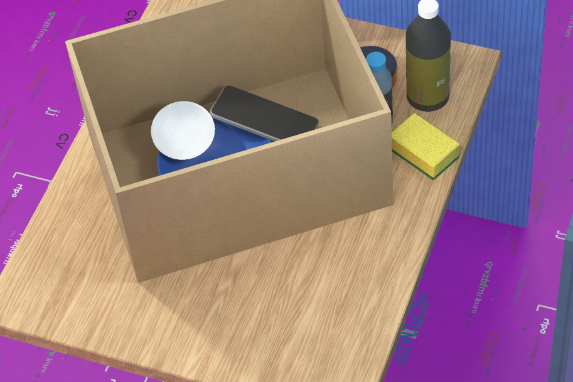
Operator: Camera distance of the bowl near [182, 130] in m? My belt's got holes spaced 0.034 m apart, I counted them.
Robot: Around 2.5 m
